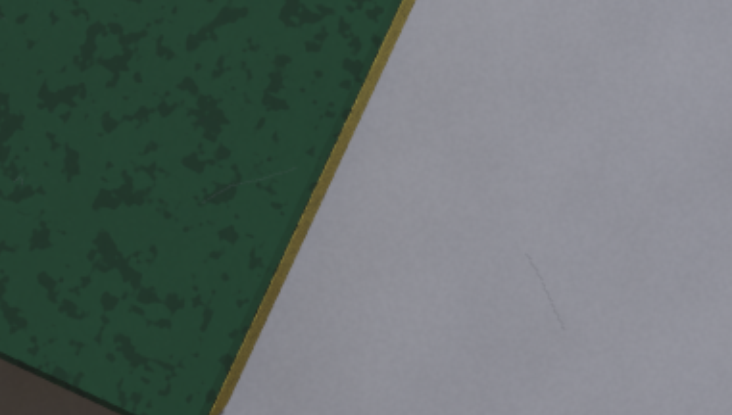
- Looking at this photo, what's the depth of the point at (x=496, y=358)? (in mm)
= 416
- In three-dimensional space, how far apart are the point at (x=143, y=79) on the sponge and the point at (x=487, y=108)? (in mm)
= 60
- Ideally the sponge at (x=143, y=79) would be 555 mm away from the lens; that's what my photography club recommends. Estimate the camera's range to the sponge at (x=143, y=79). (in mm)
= 378
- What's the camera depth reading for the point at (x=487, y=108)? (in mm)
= 415
